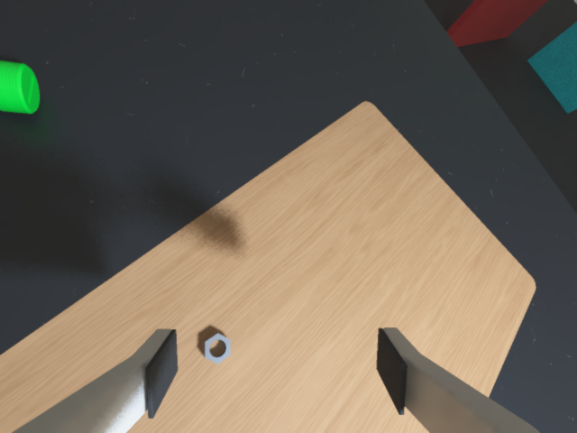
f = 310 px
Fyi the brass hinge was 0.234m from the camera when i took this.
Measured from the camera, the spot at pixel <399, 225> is 0.352m away.
